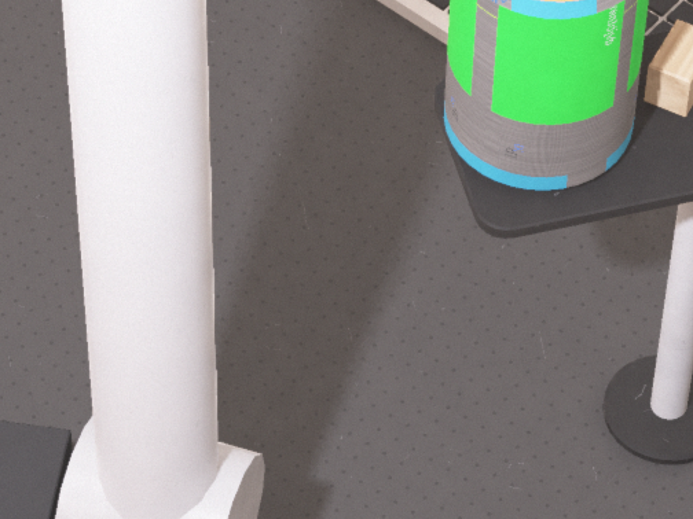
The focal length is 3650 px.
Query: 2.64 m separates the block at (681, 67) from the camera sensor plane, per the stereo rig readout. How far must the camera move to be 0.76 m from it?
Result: 1.88 m
